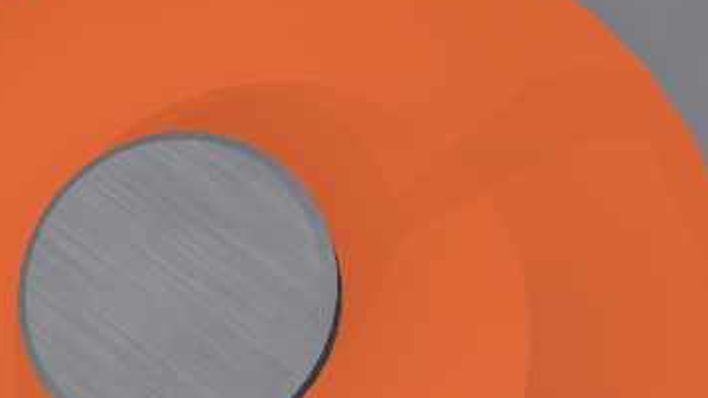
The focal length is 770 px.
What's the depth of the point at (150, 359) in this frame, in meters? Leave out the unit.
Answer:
0.192
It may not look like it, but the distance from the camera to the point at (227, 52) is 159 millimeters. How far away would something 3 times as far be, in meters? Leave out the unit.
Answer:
0.477
